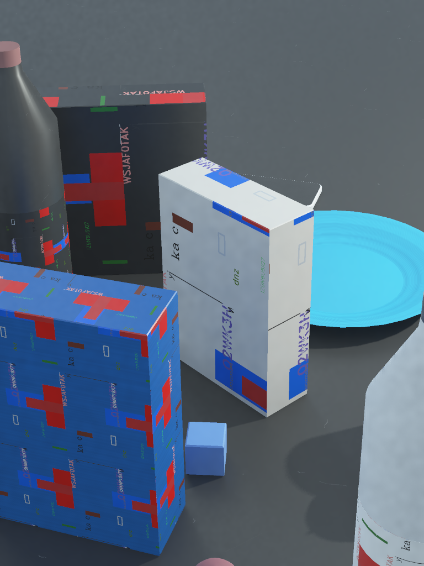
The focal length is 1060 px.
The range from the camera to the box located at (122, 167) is 118.1 cm.
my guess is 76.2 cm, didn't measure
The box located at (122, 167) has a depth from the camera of 118.1 cm.
